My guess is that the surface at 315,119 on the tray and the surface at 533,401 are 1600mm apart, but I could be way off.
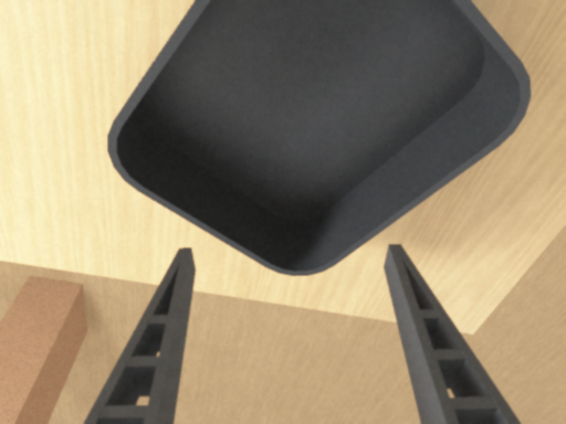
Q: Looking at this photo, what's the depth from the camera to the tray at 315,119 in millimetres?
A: About 234mm
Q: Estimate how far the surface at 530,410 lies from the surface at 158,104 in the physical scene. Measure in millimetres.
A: About 2291mm
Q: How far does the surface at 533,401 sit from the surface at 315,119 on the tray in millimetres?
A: About 2174mm
